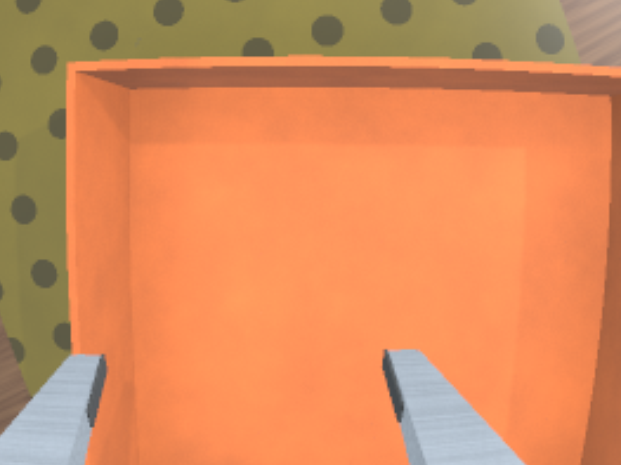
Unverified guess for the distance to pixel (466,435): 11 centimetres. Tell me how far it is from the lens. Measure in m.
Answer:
0.113 metres
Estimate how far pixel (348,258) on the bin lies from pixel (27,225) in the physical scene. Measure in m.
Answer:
0.156 metres
